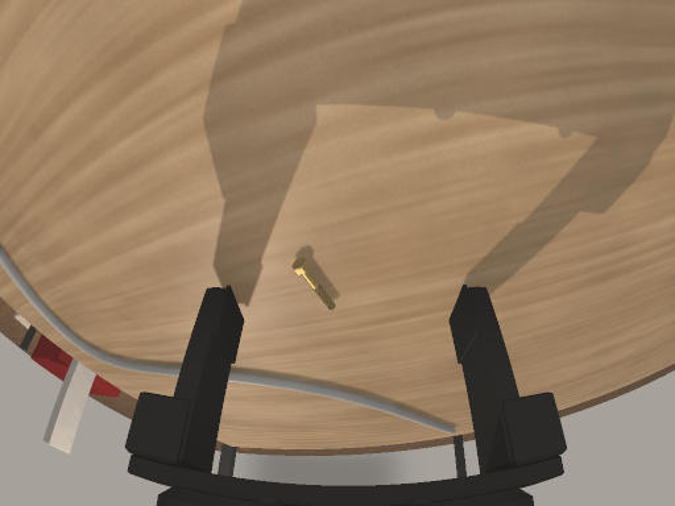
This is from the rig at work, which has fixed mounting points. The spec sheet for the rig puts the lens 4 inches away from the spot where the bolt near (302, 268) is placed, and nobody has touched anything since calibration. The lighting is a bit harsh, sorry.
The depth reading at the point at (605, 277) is 4.3 inches.
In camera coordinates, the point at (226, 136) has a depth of 3 inches.
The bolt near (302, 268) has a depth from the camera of 4 inches.
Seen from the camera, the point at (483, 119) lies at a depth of 2.7 inches.
